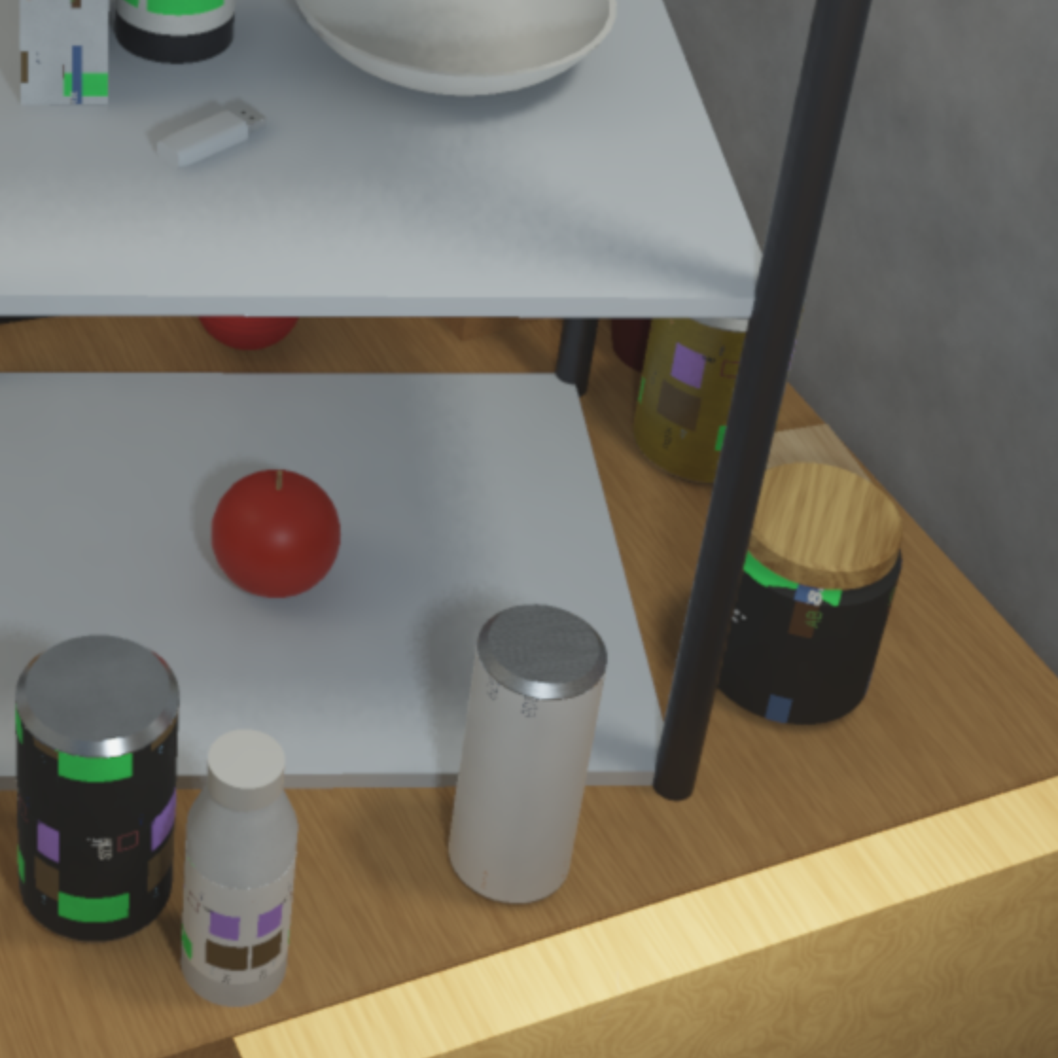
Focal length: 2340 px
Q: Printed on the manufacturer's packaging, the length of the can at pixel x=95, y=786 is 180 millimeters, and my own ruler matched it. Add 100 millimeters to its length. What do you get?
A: 280 millimeters
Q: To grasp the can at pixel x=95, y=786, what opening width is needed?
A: 86 millimeters
